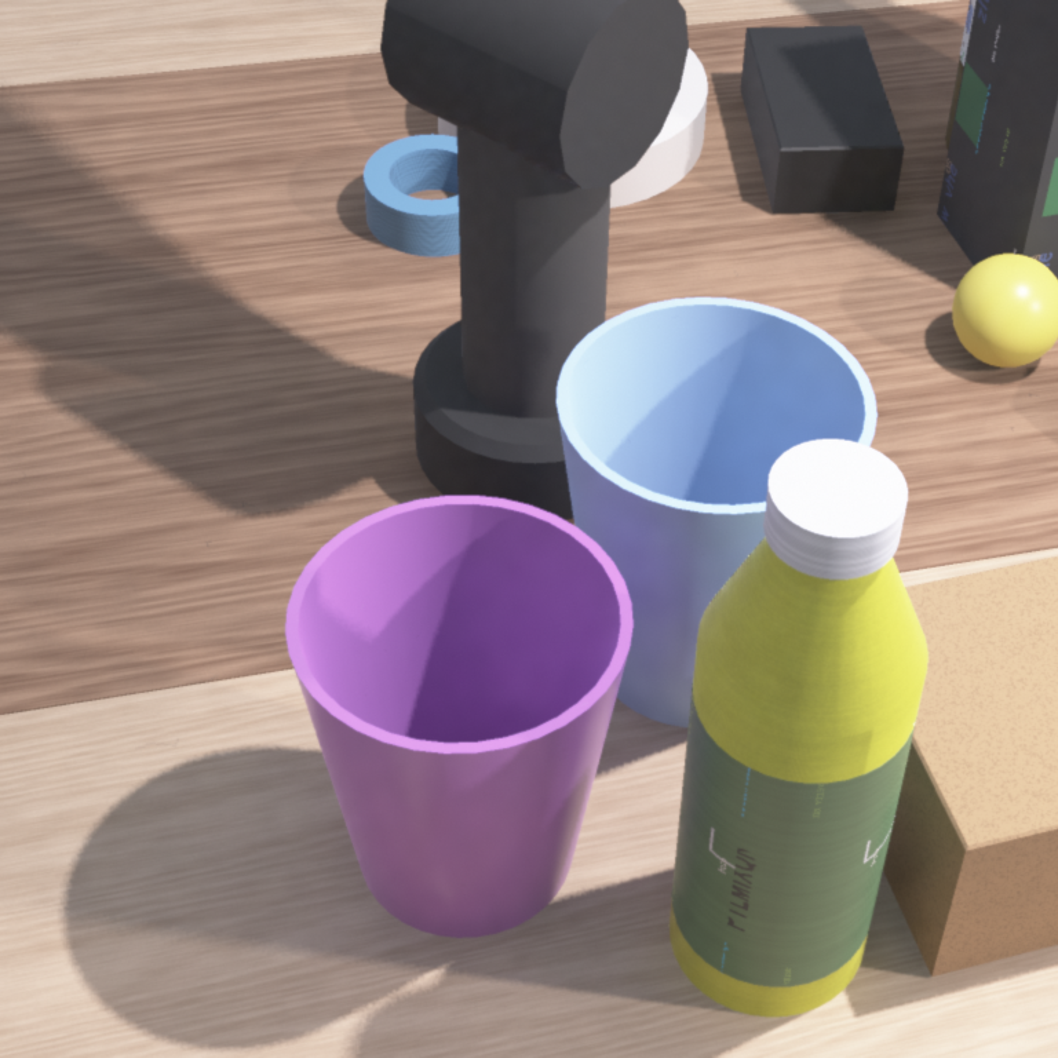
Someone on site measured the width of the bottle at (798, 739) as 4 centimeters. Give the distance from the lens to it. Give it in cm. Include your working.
Actual span ≈ 4.0 cm (as stated)
Endpoints: (688, 715), (910, 740)
Apparent span = √((910 - 688)² + (740 - 715)²) = 223 px
Focal length ≈ 2040 px
Distance from the camera = focal length · actual span / apparent span = 2040 · 4.0 / 223 = 36.6 cm
